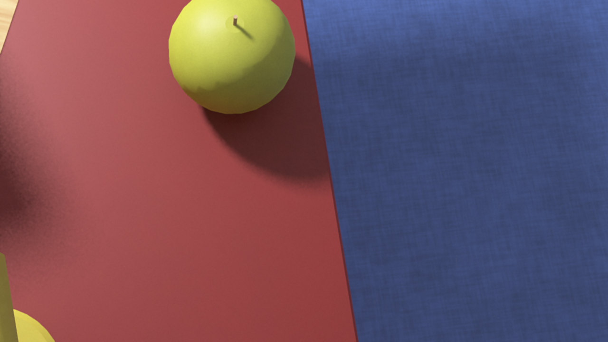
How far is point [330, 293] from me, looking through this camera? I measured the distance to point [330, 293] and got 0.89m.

According to the information above, 0.89m.

